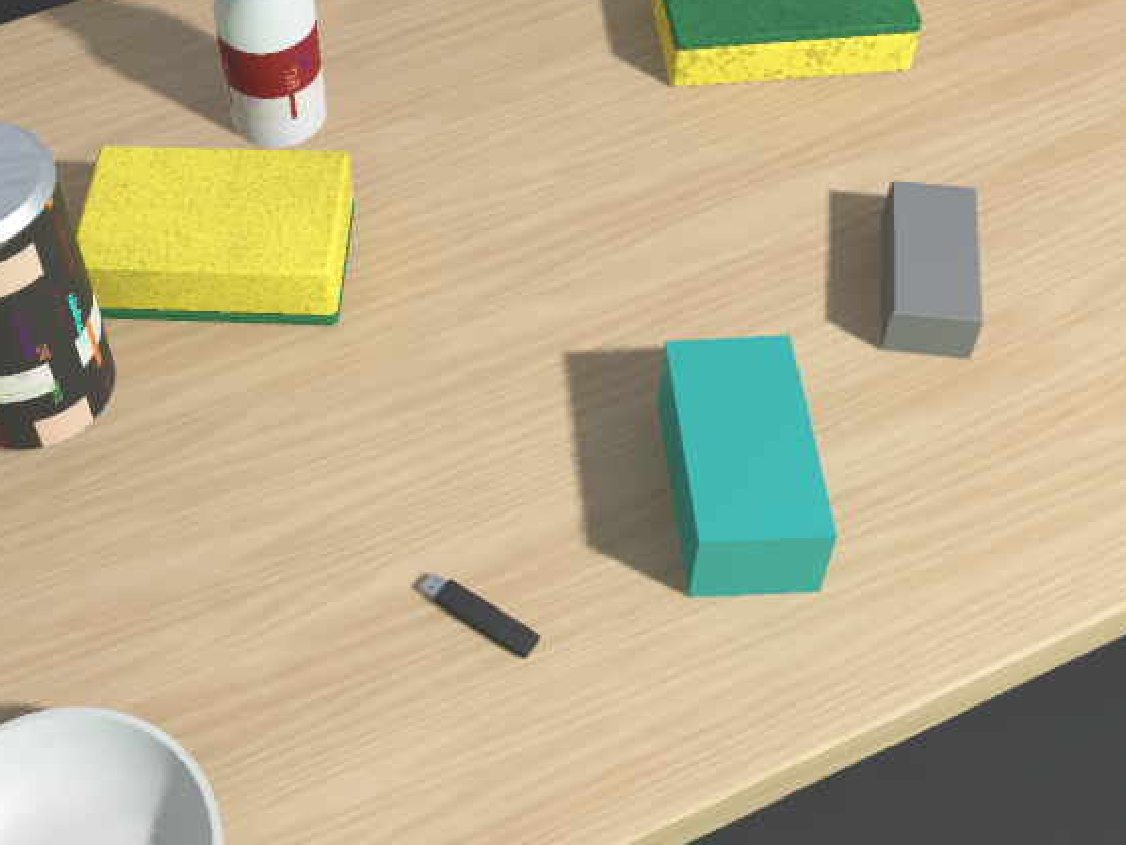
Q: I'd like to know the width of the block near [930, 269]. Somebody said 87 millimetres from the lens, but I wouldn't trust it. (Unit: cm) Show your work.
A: Distance ≈ 62.6 cm
Edge pixels: (882, 269), (979, 269)
Apparent span = 979 - 882 = 97 px
Focal length ≈ 1590 px
Real span = distance × apparent span / focal length = 62.6 × 97 / 1590 = 3.8 cm
